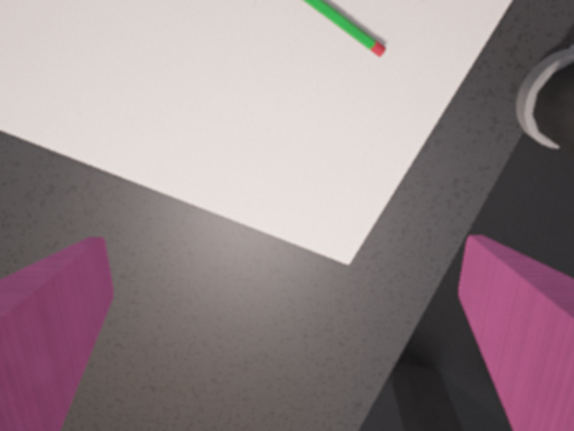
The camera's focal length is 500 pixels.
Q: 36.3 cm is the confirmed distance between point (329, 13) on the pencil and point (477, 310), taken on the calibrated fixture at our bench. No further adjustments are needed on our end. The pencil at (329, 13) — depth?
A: around 42.3 cm
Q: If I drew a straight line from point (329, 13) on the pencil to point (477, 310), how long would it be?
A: 36.3 cm
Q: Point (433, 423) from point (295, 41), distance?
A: around 135.1 cm
